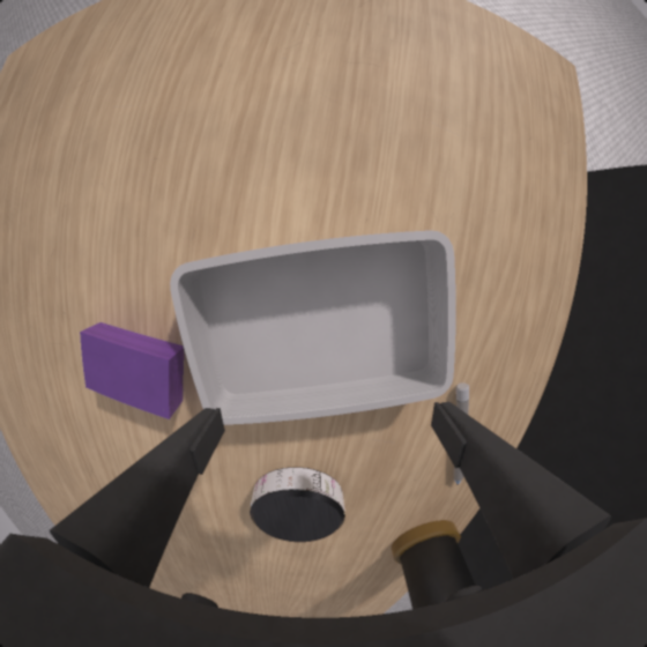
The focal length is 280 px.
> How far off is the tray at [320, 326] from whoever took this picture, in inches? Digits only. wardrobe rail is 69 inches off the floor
7.5
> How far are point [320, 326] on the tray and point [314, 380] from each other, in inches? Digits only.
1.6
